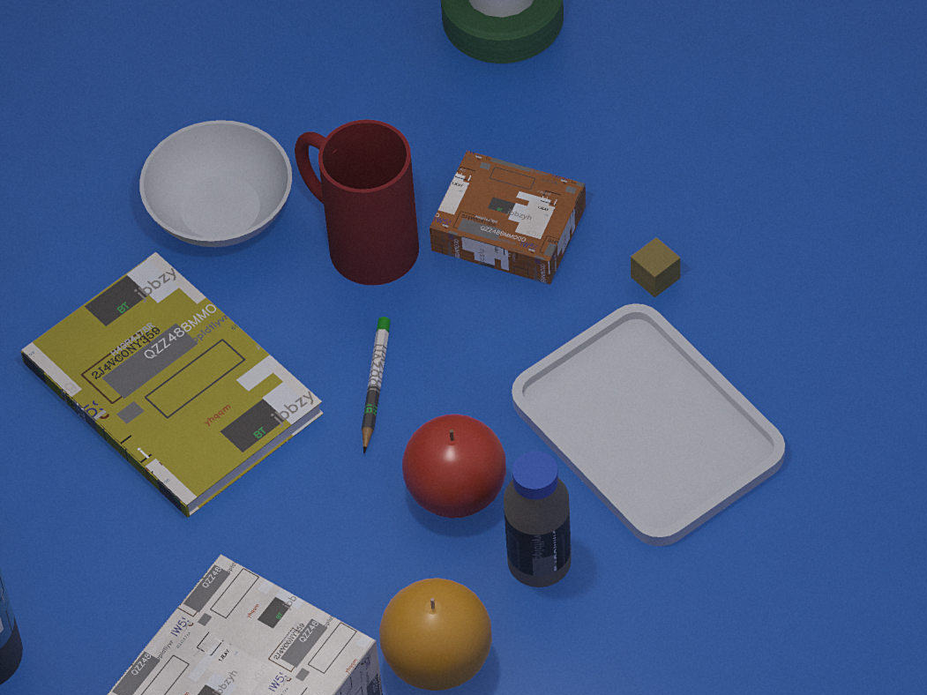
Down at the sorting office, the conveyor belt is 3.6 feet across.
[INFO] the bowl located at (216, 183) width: 0.4 feet
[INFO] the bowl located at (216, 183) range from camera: 8.8 feet
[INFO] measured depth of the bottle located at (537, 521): 7.9 feet
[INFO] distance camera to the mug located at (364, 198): 8.4 feet
